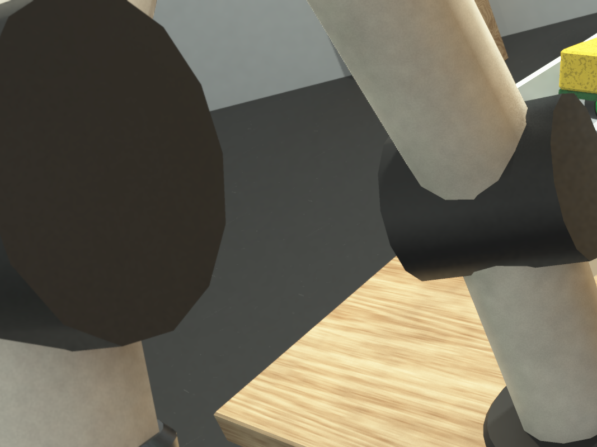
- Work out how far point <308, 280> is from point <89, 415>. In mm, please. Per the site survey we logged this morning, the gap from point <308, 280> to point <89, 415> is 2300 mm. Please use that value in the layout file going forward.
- 2300 millimeters
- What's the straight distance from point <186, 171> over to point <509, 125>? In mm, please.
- approx. 271 millimeters
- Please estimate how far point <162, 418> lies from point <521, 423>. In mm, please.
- approx. 1733 millimeters
